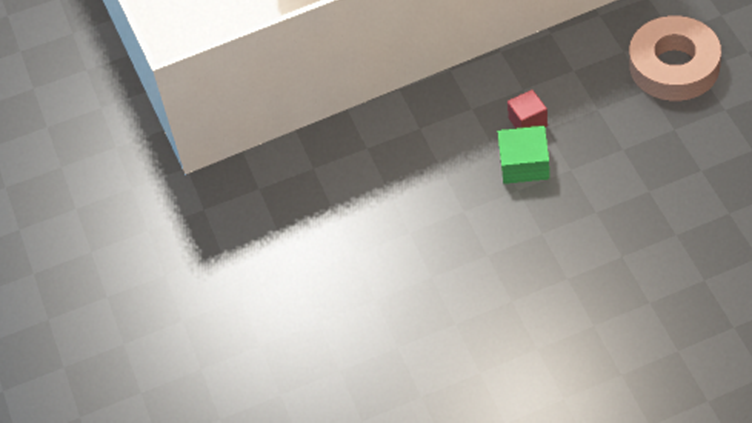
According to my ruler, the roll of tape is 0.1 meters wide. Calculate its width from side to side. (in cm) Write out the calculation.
Real size ≈ 10.0 cm (from the question)
So the width is 10.0 cm.
